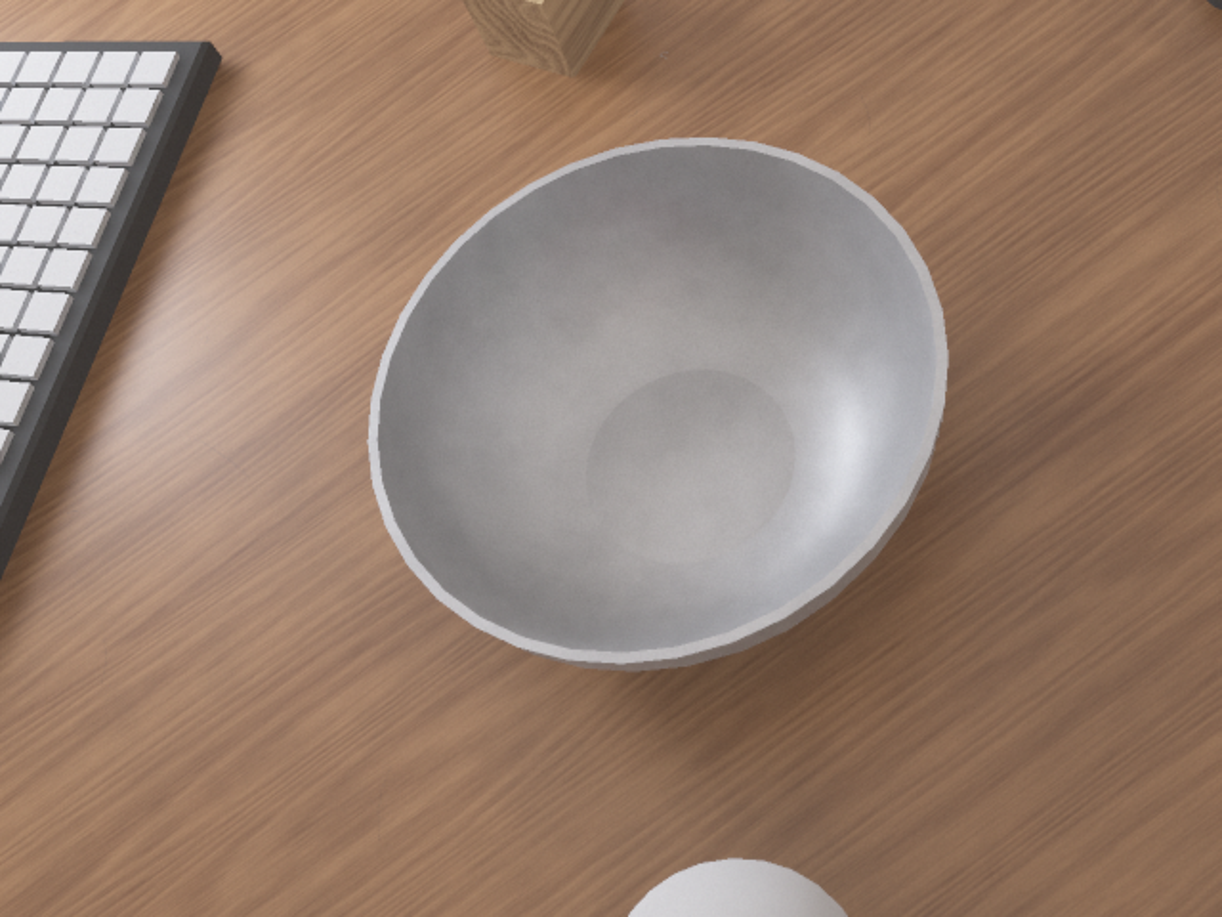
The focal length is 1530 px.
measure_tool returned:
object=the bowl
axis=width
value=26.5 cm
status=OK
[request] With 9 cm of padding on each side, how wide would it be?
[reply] It works out to 44.5 cm.
